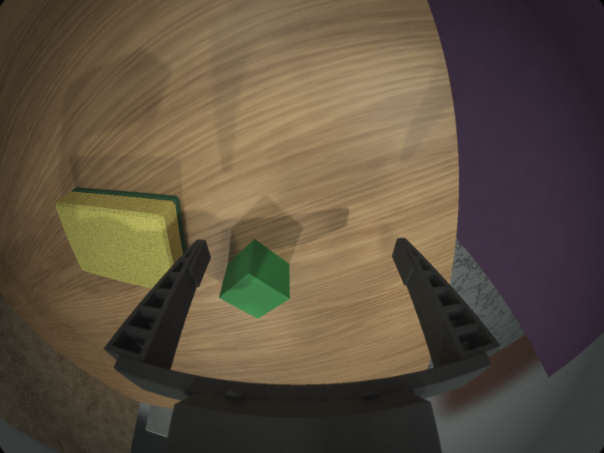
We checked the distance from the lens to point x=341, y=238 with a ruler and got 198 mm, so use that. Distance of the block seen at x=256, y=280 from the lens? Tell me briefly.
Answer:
164 mm from the camera.
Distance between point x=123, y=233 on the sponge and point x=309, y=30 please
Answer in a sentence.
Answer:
I get 195 mm.
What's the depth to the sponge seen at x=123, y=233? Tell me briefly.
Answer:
144 mm from the camera.
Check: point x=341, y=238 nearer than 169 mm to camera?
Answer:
Nope
